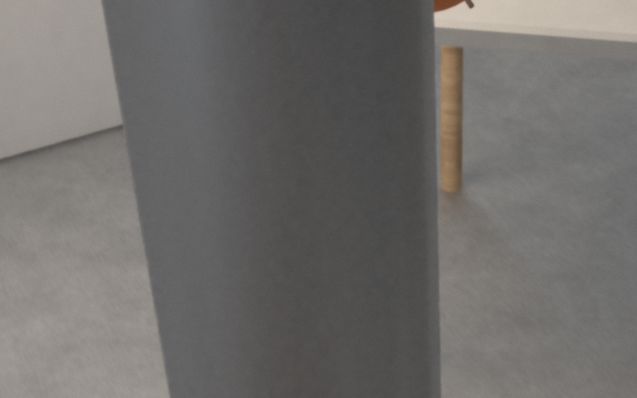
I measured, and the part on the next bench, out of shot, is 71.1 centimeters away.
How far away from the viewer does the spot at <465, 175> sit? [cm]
244.2 centimeters
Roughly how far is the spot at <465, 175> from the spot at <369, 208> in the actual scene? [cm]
206.2 centimeters
